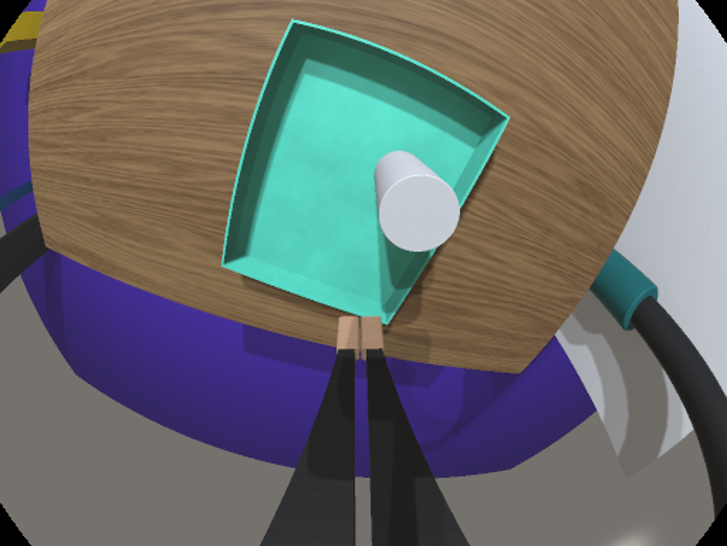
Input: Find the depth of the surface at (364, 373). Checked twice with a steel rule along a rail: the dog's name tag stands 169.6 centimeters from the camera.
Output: approximately 180.7 centimeters
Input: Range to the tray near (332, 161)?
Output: approximately 18.5 centimeters
